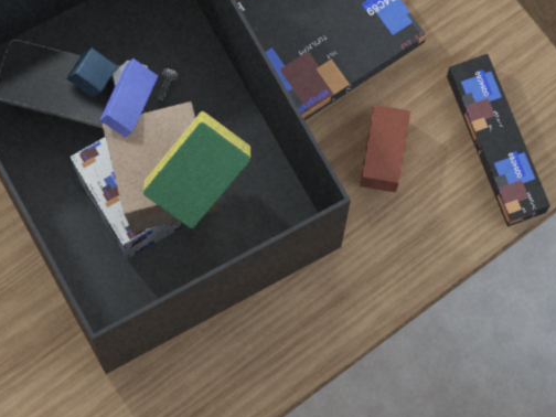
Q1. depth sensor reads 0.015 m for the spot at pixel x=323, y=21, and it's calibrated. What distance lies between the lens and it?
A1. That 0.015 m doesn't fit this picture. I'd estimate 2.4 m.

